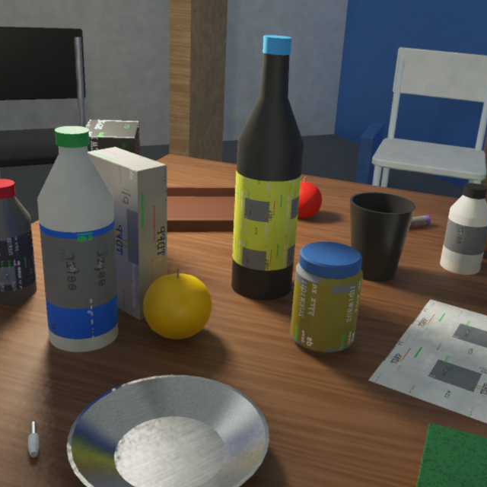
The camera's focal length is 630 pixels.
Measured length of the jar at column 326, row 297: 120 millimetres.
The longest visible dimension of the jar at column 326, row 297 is 120 millimetres.
